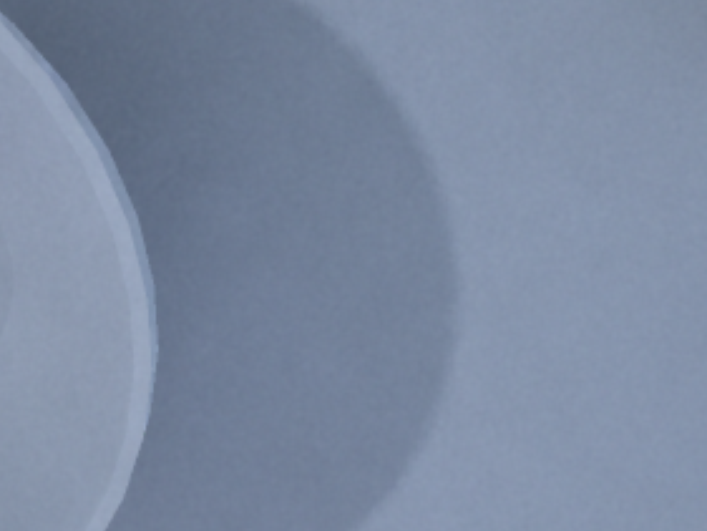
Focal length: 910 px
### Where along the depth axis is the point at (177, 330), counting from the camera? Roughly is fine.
Around 22 centimetres.

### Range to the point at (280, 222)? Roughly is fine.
Around 21 centimetres.

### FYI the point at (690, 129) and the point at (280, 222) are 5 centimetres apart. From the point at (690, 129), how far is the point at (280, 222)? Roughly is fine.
5 centimetres.

